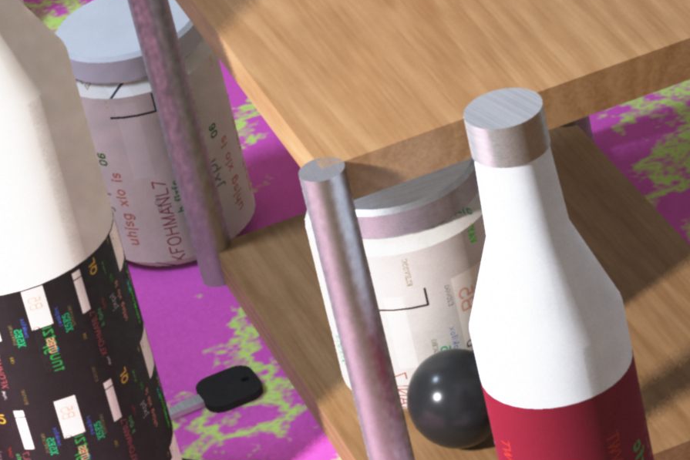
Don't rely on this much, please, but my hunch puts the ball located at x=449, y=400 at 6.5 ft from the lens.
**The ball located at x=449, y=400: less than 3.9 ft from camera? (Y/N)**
N

